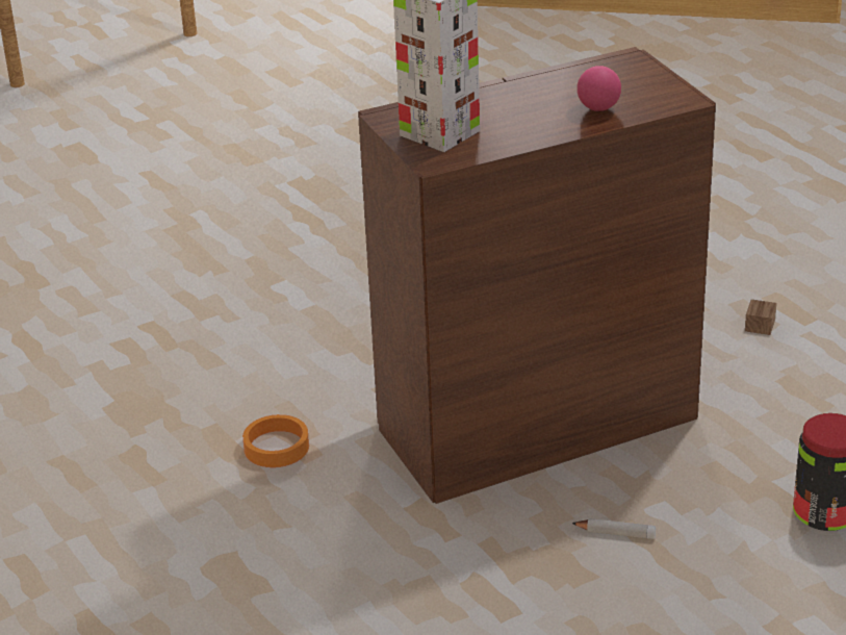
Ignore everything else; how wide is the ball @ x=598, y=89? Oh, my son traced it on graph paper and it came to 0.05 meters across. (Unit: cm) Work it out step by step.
Physical span ≈ 5.0 cm (your figure)
So the width is 5.0 cm.
